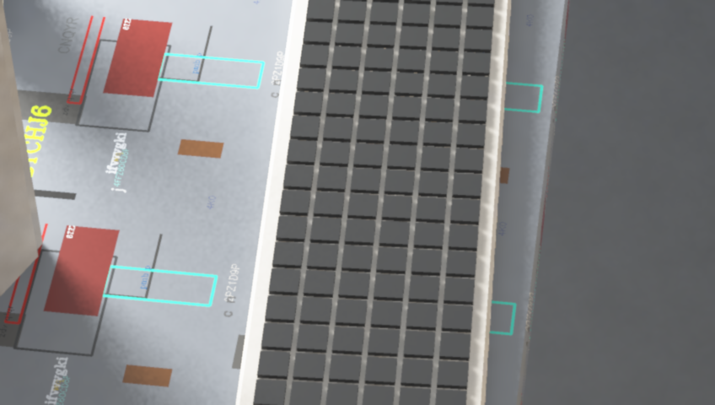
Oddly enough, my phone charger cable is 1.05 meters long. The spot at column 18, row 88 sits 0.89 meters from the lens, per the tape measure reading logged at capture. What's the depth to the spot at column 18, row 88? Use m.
0.89 meters
